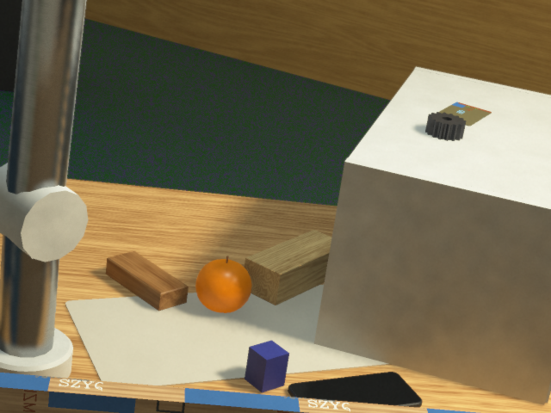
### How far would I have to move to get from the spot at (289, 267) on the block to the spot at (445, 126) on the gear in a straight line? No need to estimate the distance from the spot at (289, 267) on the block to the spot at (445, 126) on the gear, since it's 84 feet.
84 feet can't be right. It looks like about 0.9 feet.

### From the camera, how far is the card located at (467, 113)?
I'd say 5.4 feet.

